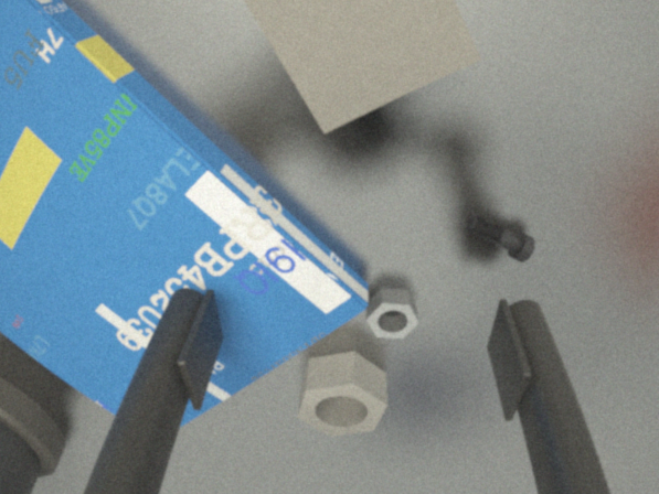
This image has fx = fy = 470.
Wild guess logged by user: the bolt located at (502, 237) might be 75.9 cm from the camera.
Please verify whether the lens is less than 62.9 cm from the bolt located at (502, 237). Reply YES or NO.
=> YES
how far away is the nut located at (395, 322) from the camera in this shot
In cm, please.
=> 16.7 cm
